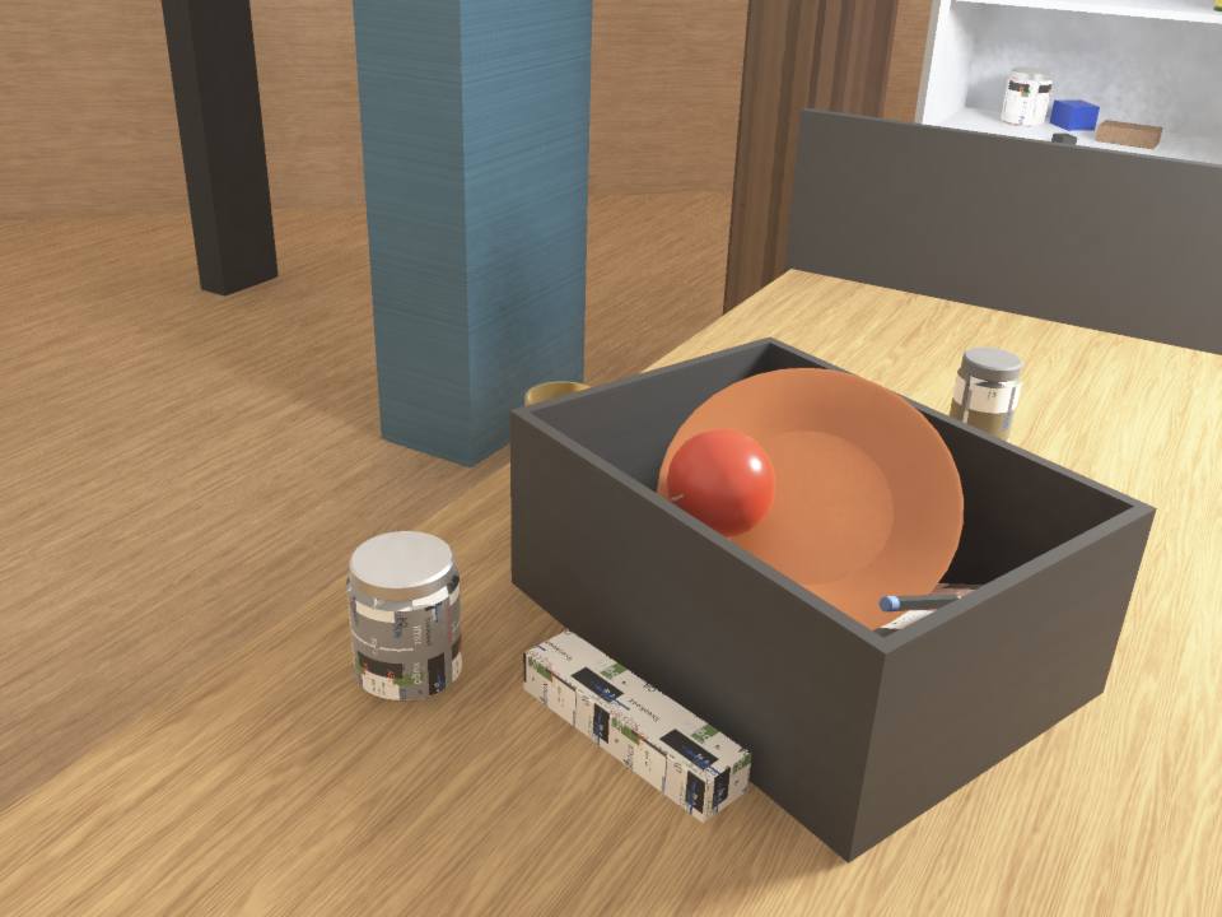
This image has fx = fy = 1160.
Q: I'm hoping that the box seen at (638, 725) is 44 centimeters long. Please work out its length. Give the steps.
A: Depth ≈ 84.5 cm
Edge pixels: (537, 646), (738, 796)
Size in the image = √((738 - 537)² + (796 - 646)²) = 251 px
Real size = depth × size in the image / focal length = 84.5 × 251 / 1160 = 18.3 cm
